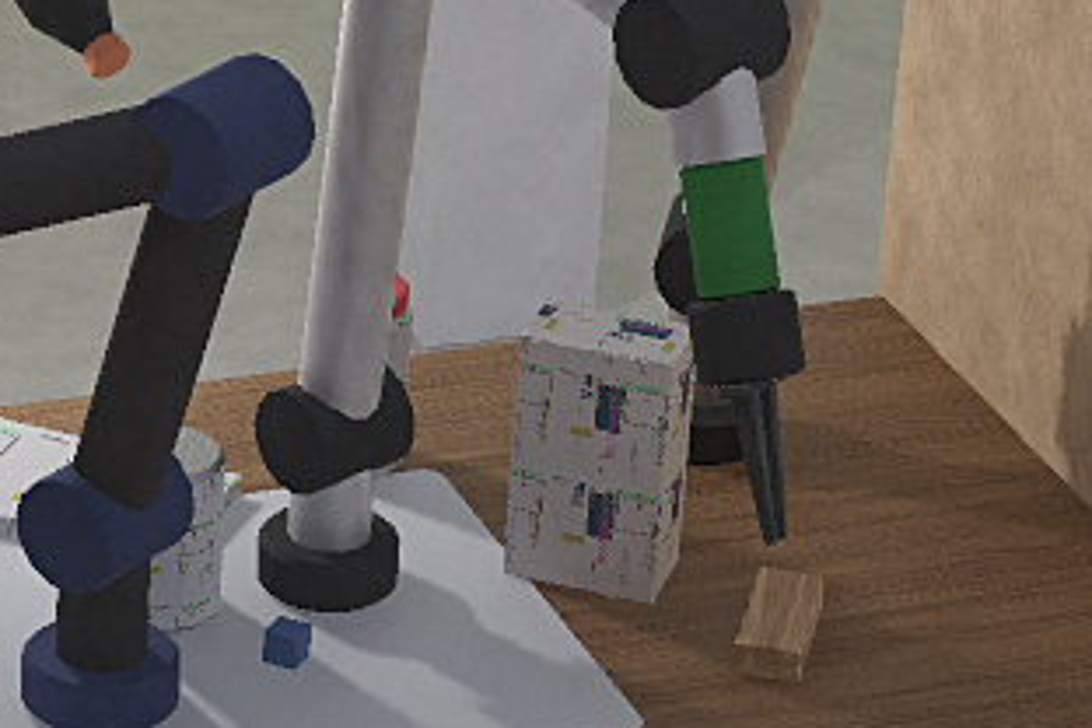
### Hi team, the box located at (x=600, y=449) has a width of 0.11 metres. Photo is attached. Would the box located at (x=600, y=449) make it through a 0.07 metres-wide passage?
no

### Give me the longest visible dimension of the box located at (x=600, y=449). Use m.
0.19 metres

